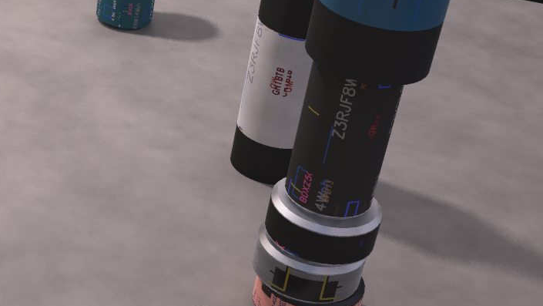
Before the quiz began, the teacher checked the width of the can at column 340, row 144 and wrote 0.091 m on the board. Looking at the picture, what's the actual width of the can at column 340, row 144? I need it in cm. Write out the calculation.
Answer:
True size: about 9.1 cm (as stated)
So the width is 9.1 cm.
